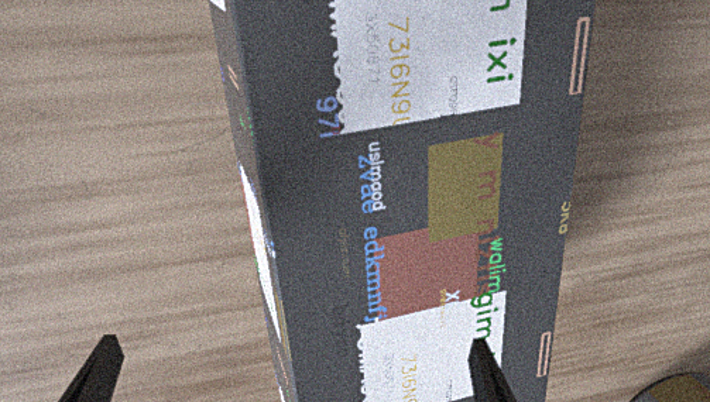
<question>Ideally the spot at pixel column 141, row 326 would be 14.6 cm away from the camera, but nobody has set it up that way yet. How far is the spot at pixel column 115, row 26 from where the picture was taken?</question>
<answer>16.5 cm</answer>
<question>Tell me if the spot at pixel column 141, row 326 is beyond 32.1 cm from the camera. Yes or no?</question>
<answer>no</answer>
